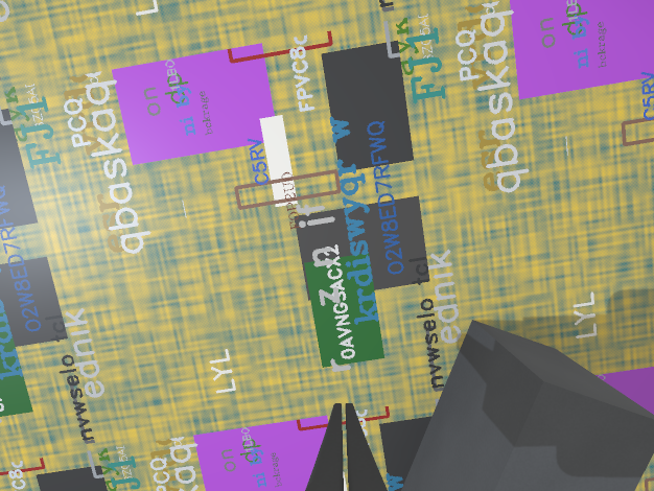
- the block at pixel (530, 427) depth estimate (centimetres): 12
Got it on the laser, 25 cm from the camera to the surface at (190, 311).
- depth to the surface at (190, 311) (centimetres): 25
